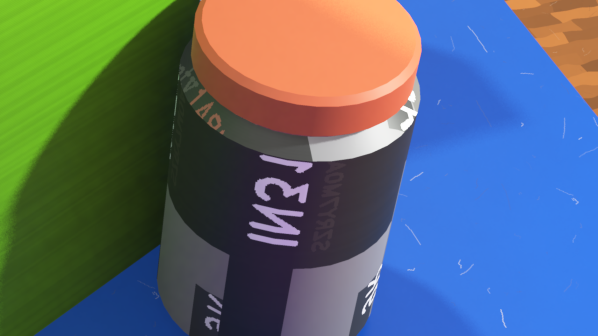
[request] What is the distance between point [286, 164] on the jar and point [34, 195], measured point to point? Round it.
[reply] 8 centimeters
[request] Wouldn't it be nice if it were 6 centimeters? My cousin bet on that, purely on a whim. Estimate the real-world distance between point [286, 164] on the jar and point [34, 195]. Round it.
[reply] 8 centimeters
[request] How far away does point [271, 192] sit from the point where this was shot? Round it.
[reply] 50 centimeters
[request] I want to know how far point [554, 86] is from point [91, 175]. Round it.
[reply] 23 centimeters
